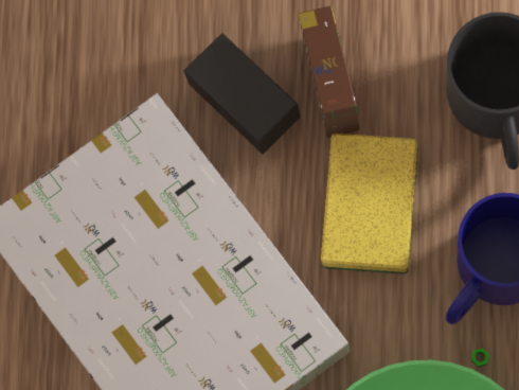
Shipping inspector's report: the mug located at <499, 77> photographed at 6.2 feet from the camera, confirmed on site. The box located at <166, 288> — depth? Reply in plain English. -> Depth: 6 feet.
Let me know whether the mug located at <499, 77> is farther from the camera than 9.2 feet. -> no
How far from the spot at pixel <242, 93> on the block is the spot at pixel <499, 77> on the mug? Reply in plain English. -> It comes to 0.7 feet.
